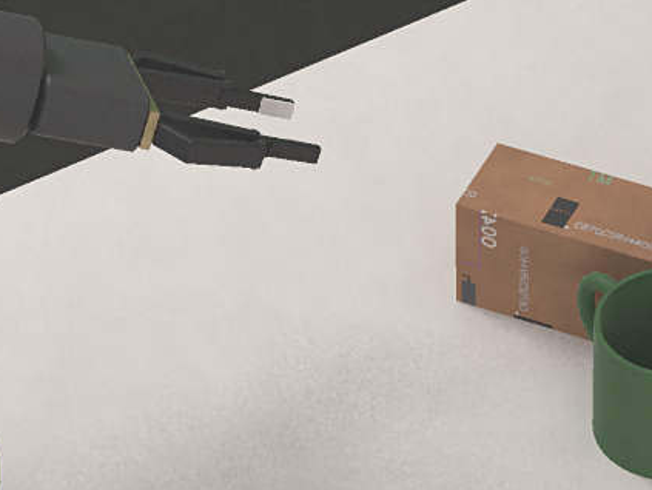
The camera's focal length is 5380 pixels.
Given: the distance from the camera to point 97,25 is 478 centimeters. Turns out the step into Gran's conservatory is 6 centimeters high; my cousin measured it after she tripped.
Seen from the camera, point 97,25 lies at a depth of 478 centimeters.
